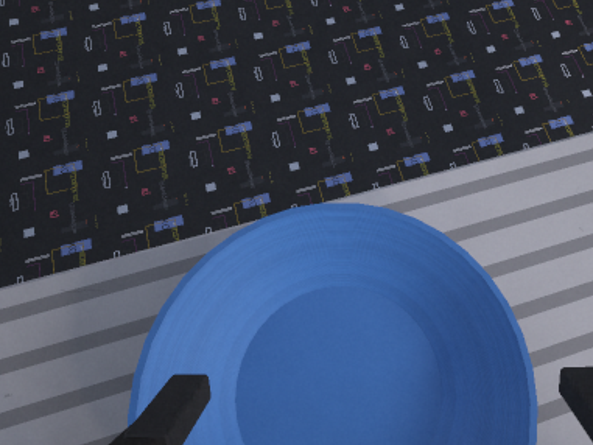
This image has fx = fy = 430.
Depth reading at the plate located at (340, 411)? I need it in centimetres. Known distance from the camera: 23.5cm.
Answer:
23.5 cm
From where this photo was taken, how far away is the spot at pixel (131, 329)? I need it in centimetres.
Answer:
around 27.1 cm
